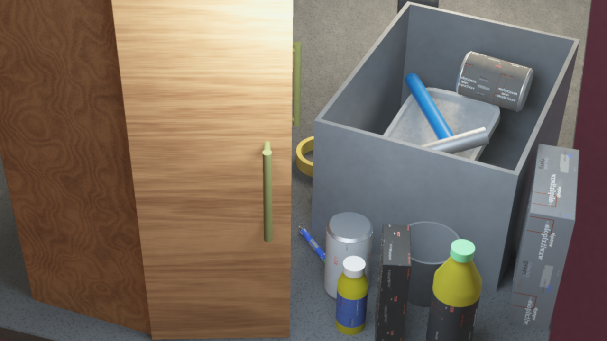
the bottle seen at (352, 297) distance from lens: 1.32 m
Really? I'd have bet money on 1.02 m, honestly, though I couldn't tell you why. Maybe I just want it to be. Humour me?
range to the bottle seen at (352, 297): 1.32 m
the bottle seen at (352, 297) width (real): 0.04 m
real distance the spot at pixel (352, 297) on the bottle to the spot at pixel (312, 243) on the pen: 0.2 m
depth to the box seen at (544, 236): 1.28 m
